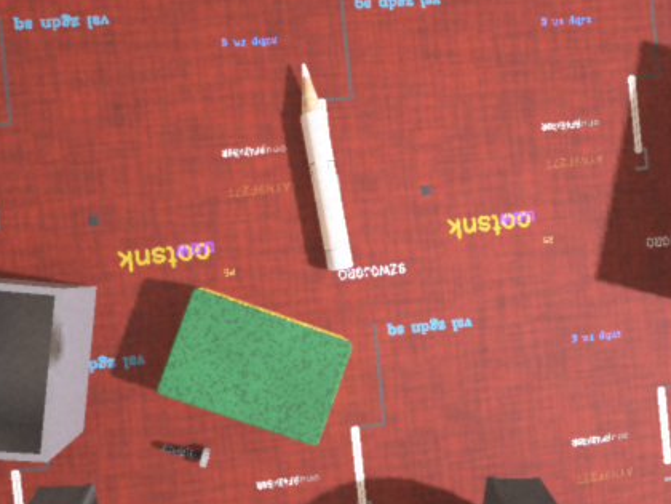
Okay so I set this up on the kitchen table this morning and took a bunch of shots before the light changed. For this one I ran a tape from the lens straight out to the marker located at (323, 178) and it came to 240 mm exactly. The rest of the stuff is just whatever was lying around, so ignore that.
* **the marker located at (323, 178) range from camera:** 240 mm
